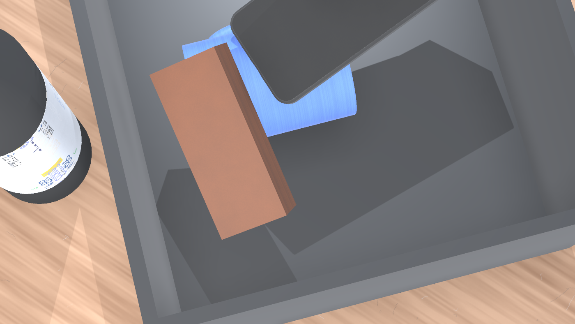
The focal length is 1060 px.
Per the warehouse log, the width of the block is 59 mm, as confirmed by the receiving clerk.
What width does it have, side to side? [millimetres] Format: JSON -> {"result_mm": 59}
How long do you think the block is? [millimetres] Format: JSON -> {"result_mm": 128}
